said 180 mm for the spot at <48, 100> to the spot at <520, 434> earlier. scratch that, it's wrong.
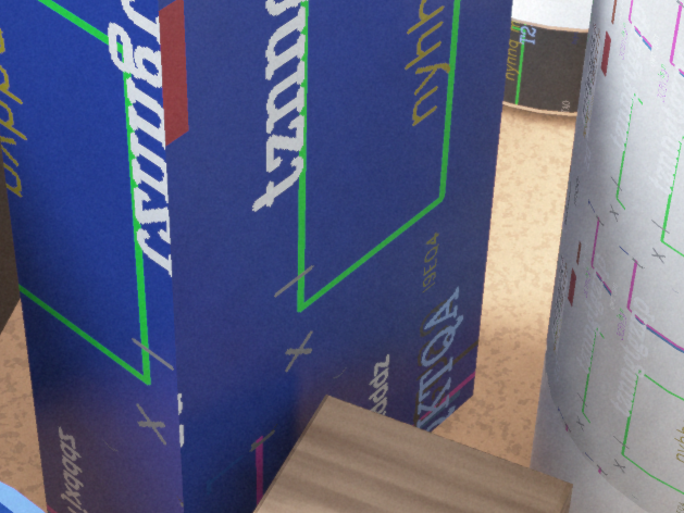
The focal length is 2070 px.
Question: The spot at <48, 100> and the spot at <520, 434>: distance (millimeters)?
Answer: 153

